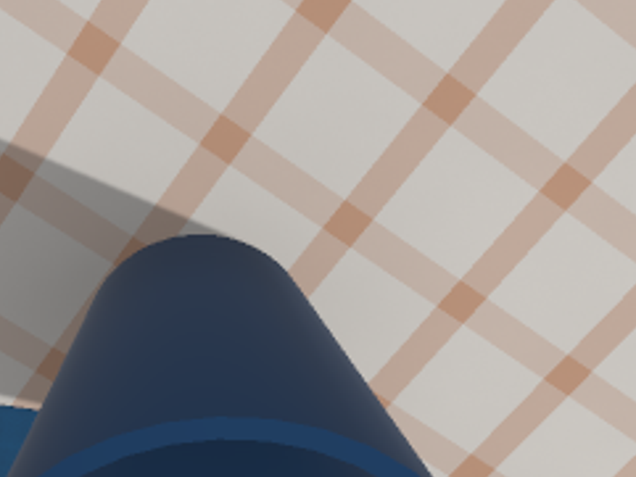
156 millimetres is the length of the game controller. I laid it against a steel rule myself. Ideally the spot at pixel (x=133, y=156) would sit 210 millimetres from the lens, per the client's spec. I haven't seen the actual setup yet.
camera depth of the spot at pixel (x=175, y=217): 188 millimetres
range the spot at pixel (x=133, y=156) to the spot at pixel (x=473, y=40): 69 millimetres
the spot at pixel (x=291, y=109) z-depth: 184 millimetres
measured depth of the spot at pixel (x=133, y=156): 182 millimetres
